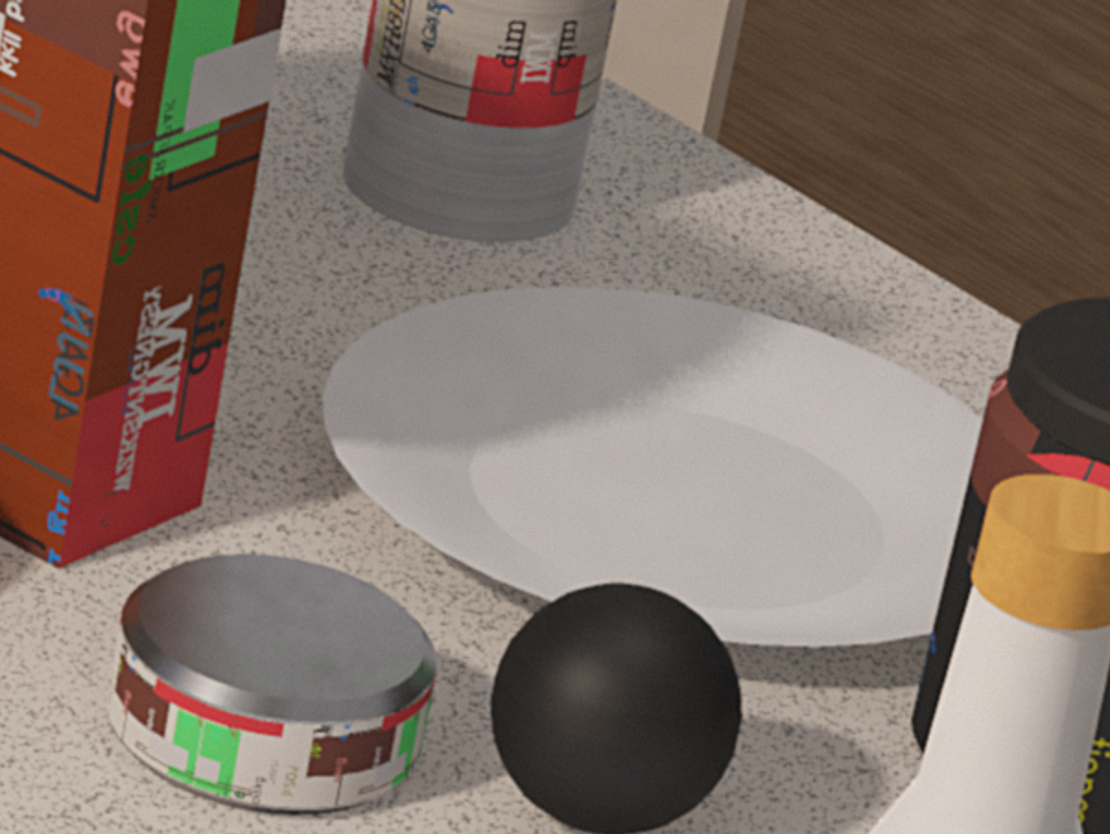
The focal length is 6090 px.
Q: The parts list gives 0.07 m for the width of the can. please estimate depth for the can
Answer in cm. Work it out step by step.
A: True size = 7.0 cm (from the question)
Opposite edges: (113, 658), (428, 710)
Apparent size = √((428 − 113)² + (710 − 658)²) = 319 px
Distance from the camera = focal length × true size / apparent size = 6090 × 7.0 / 319 = 133.6 cm
